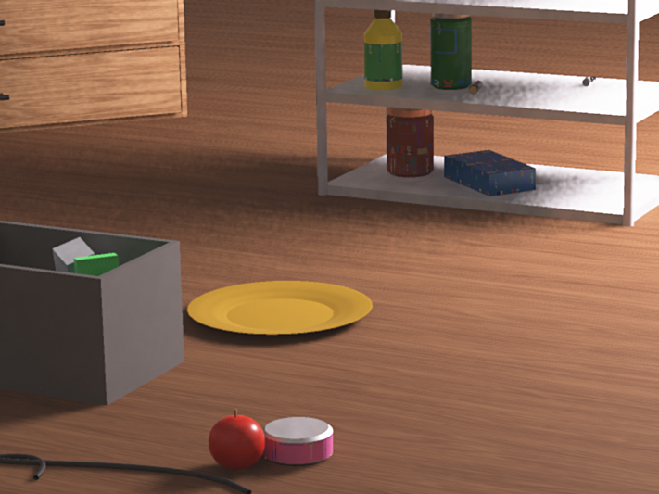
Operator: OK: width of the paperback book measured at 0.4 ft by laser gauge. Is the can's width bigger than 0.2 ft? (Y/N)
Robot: Y.
